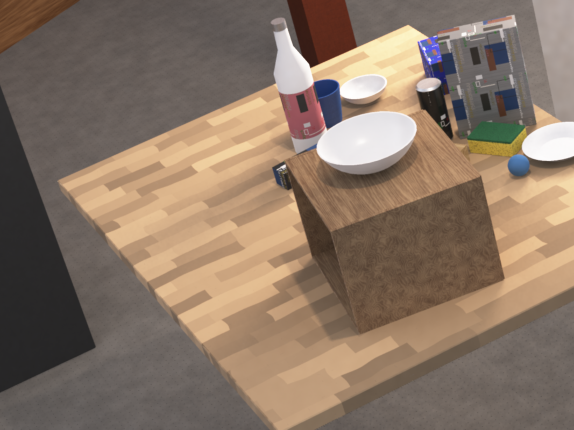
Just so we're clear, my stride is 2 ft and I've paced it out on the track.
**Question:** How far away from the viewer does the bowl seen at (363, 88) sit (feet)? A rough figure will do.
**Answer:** Around 14 ft.

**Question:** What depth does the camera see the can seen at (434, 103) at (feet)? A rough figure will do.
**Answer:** 13 ft or so.

